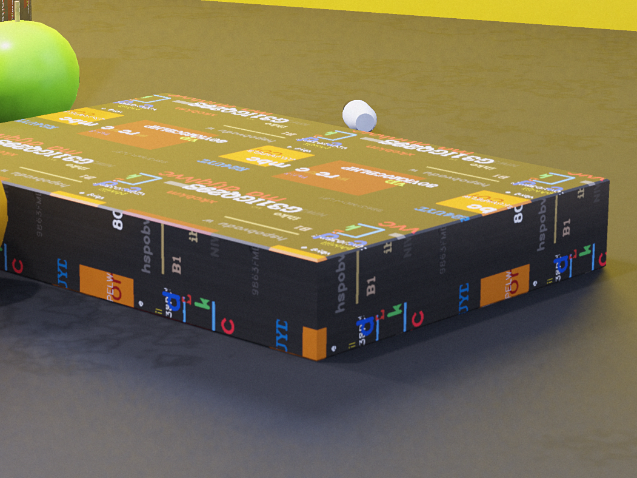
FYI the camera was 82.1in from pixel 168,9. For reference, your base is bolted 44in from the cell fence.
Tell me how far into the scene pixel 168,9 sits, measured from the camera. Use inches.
82.1in
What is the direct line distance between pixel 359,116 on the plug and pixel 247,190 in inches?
14.9in
